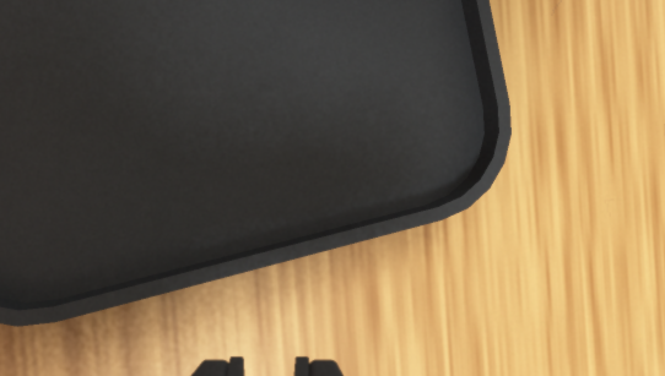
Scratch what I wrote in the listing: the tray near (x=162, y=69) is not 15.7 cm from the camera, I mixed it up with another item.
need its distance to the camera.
roughly 18.1 cm
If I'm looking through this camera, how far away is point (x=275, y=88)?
roughly 18.9 cm
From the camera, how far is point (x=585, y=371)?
roughly 22 cm
